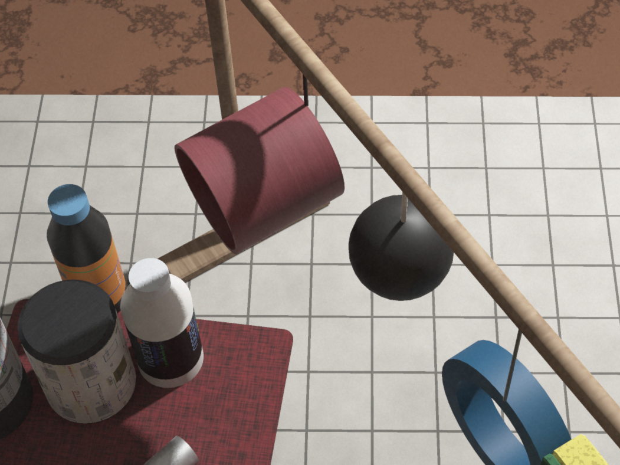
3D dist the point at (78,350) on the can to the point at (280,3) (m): 1.46
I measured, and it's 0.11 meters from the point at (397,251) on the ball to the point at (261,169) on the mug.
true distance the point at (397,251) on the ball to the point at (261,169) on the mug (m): 0.11
